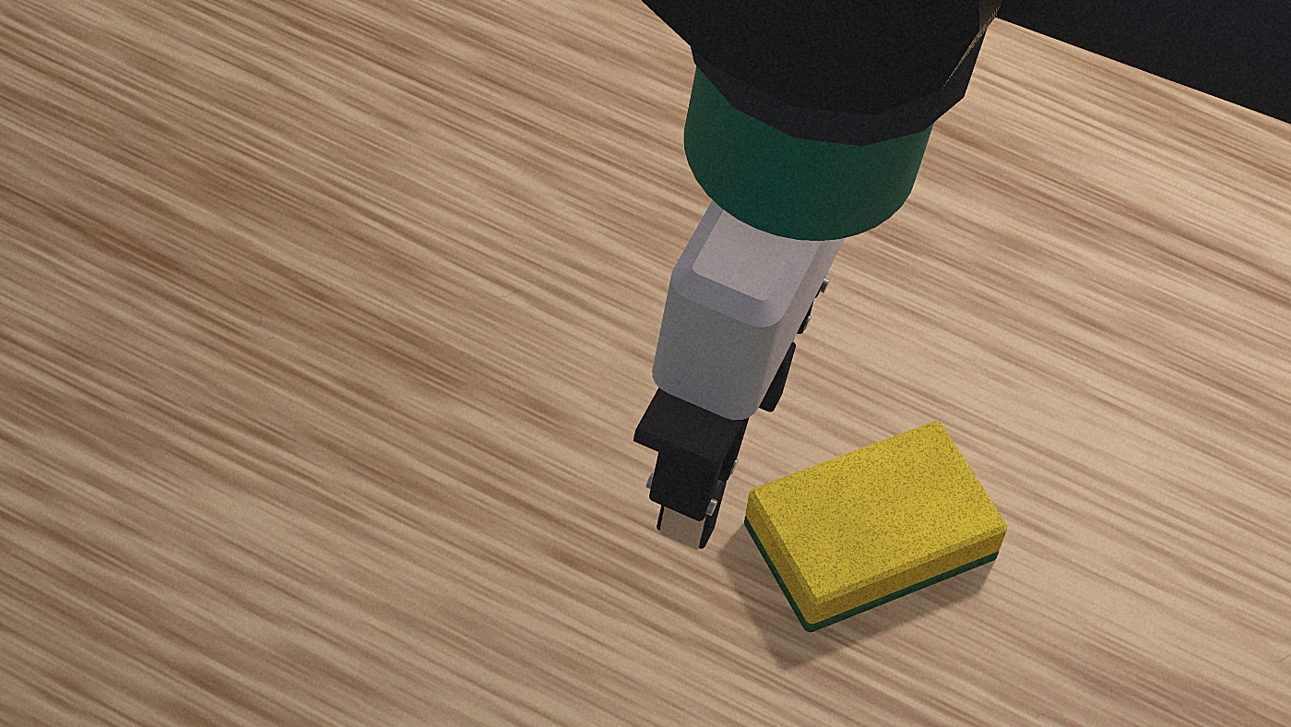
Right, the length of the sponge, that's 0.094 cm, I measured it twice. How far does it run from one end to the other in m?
About 0.094 metres, going by the photo. Is 0.094 cm a typo?
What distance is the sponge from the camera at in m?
0.933 metres
